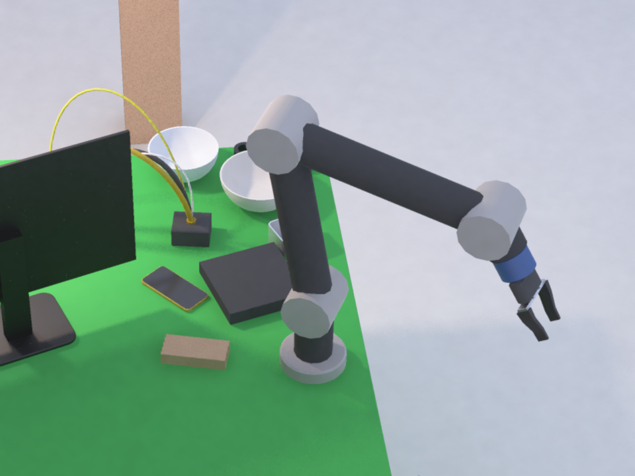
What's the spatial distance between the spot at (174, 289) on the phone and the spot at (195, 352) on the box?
22 centimeters
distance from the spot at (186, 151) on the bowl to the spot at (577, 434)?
125 centimeters
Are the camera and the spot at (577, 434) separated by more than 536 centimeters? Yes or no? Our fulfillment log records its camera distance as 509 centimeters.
No
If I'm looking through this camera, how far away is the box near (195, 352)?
414 centimeters
